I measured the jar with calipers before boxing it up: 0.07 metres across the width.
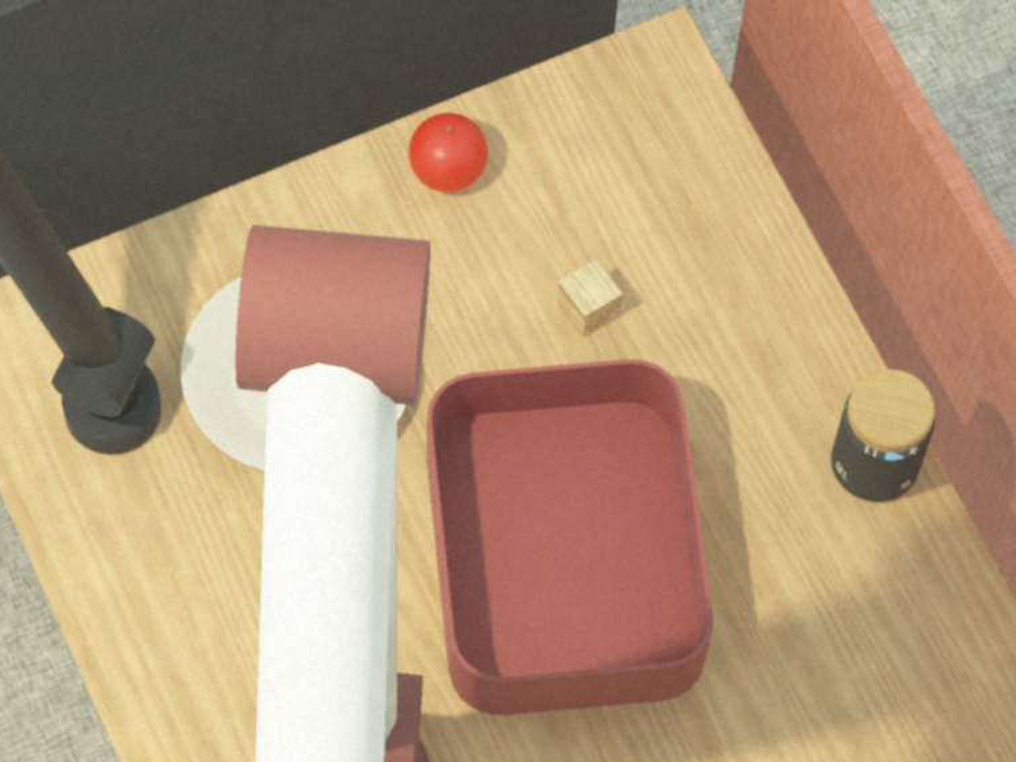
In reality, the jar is 0.07 metres wide.
